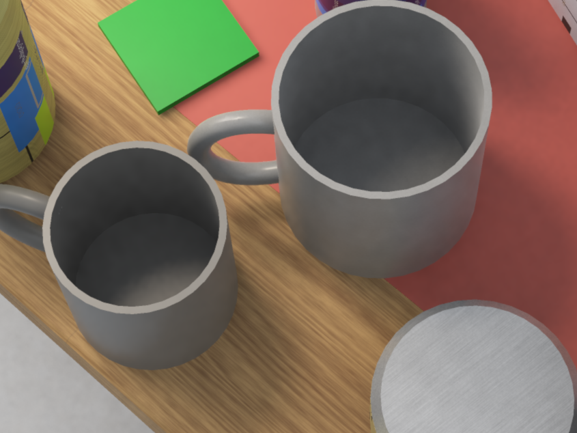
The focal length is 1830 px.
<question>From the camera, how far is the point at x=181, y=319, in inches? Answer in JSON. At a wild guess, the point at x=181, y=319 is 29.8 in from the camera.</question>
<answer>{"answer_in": 28.7}</answer>
